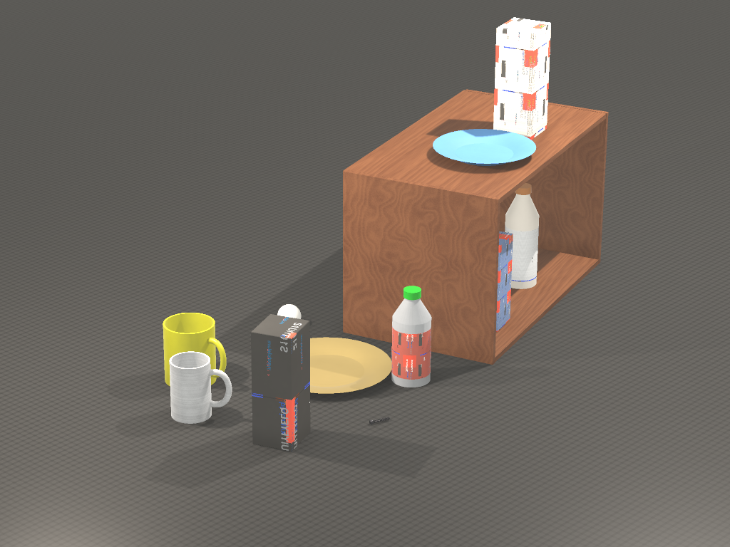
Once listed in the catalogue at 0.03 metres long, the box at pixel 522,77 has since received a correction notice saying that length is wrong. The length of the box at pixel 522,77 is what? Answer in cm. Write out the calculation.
Depth ~ 382.0 cm
Edge pixels: (519, 134), (524, 19)
Span in the image = sqrt((524 - 519)**2 + (134 - 19)**2) = 115 px
Focal length ~ 2130 px
Real span = depth * span in the image / focal length = 382.0 * 115 / 2130 = 20.6 cm
